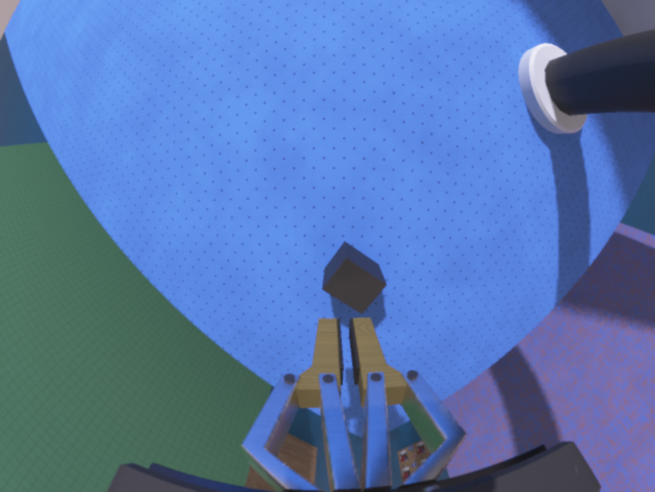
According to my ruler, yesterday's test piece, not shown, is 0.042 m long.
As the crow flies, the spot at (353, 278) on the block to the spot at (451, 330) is 0.139 m.
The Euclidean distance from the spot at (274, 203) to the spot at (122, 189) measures 0.166 m.
